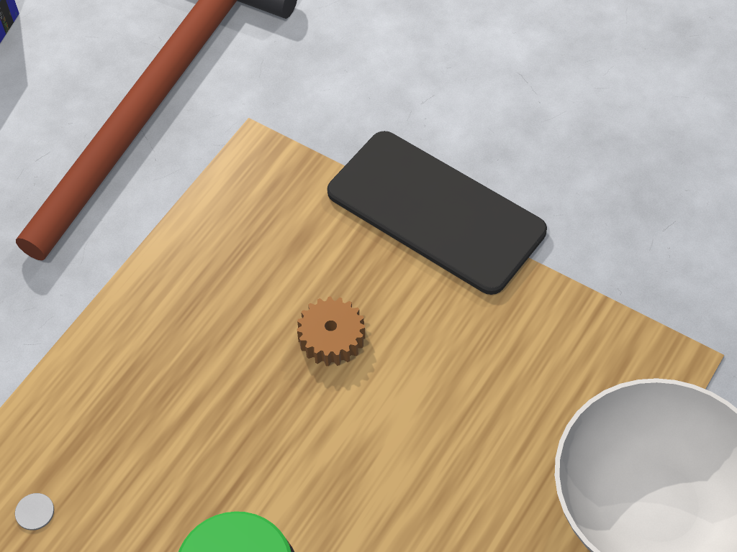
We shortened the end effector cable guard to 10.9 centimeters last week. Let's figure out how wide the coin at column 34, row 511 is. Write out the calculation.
Depth ≈ 87.5 cm
Edges: (15, 511), (53, 511)
Apparent size = 53 - 15 = 38 px
Focal length ≈ 1340 px
Physical size = depth × apparent size / focal length = 87.5 × 38 / 1340 = 2.5 cm
